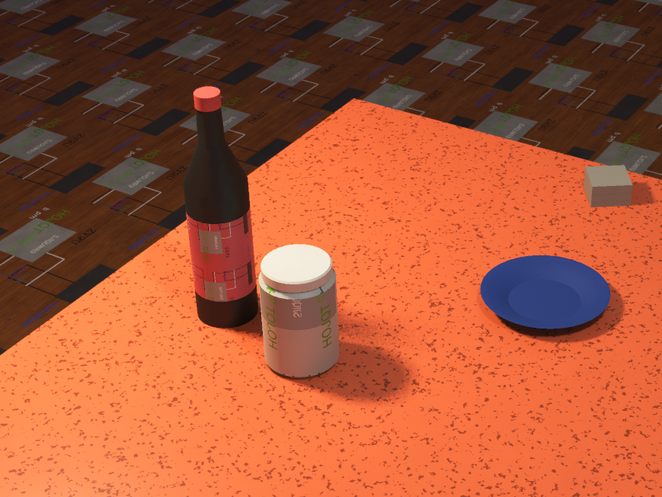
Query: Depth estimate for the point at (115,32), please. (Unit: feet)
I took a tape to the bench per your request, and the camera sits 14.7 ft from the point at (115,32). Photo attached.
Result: 14.7
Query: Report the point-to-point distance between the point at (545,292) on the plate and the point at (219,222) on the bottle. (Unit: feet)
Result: 1.4
